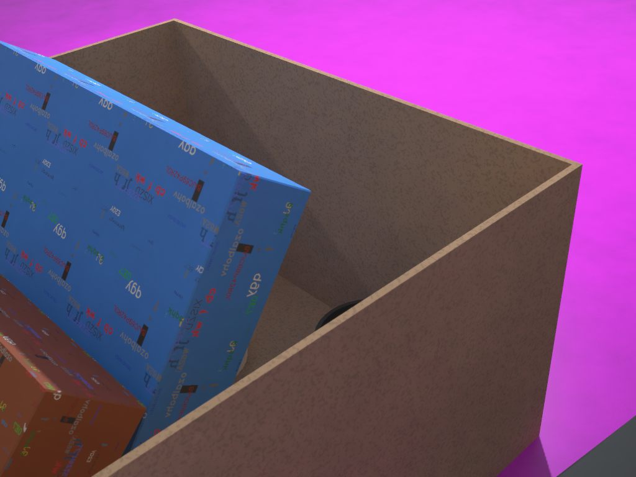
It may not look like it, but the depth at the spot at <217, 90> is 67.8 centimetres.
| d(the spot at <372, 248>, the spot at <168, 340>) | 24.8 centimetres |
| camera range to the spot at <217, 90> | 67.8 centimetres |
